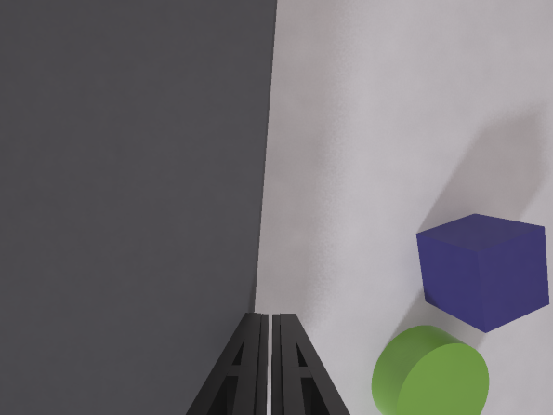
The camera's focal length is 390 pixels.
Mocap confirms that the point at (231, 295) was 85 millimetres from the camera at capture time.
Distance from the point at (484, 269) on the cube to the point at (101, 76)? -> 158 millimetres
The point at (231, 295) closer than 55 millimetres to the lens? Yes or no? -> No
